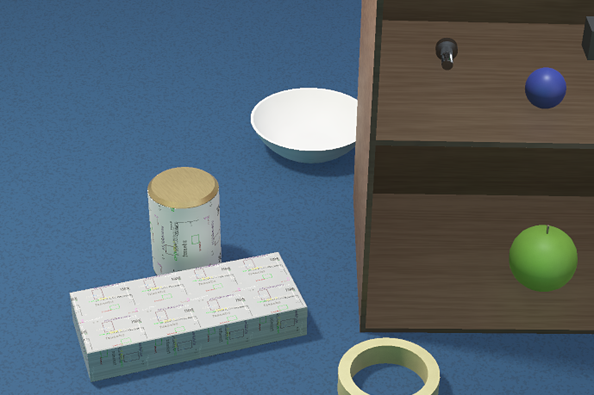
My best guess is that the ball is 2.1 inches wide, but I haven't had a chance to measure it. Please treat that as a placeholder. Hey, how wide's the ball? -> ~1.5 inches
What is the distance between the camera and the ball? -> ~46.1 inches
